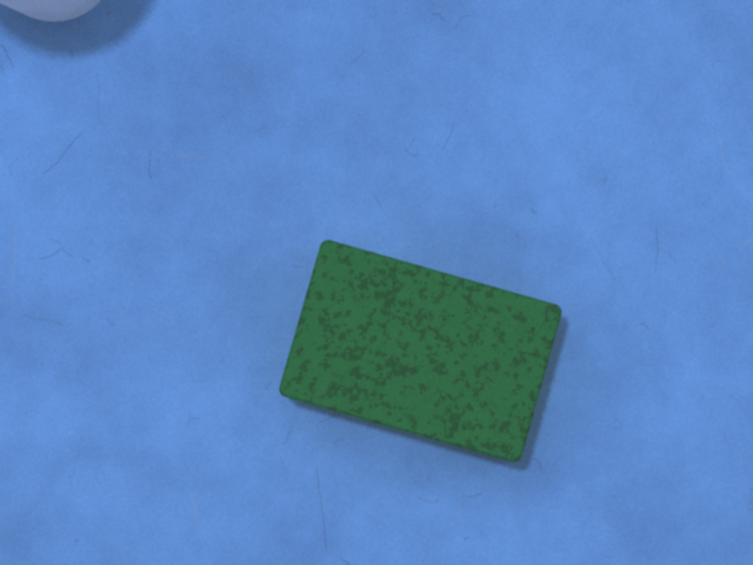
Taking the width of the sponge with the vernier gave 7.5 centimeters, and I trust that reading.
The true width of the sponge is 7.5 centimeters.
